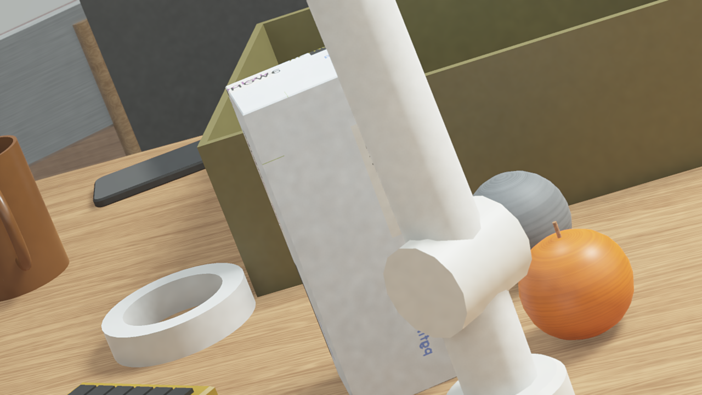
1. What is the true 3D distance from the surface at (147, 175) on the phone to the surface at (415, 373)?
Around 25.9 inches
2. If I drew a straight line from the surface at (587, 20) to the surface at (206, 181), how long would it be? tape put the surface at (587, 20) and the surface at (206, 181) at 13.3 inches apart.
13.3 inches
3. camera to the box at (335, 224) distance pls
Around 46.3 inches
